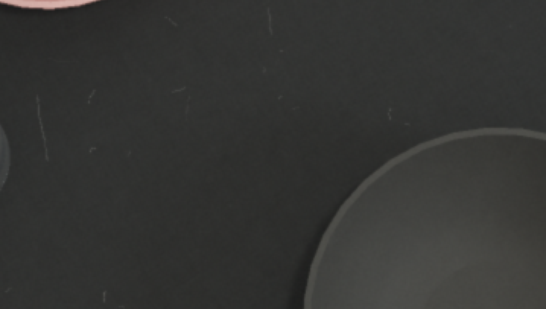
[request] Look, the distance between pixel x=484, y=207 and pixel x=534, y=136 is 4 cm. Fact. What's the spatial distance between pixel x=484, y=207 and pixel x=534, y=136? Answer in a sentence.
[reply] No need to estimate: it's 4 cm.
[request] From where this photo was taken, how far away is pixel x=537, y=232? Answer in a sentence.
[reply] The depth is 96 cm.
